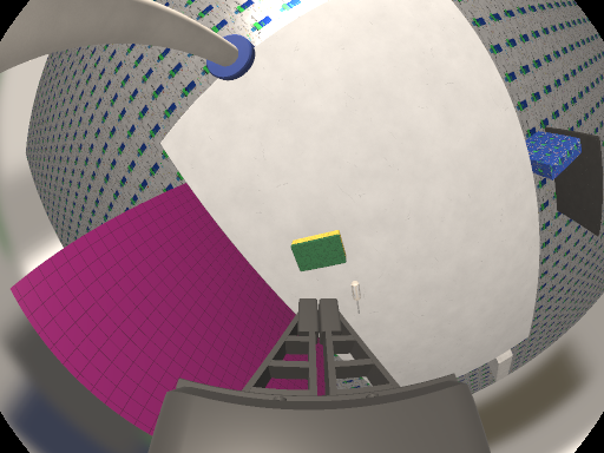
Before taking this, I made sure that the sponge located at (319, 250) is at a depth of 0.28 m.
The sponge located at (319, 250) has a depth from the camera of 0.28 m.
